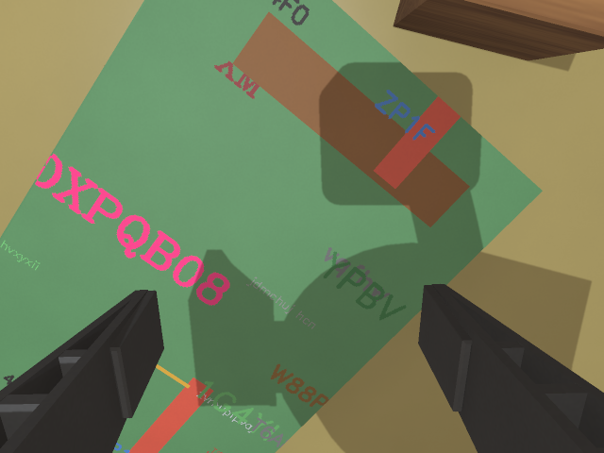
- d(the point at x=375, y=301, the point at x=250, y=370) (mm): 59
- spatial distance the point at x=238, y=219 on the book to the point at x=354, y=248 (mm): 44
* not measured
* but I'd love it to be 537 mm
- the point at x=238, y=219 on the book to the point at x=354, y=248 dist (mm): 44
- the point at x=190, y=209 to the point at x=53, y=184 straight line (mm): 50
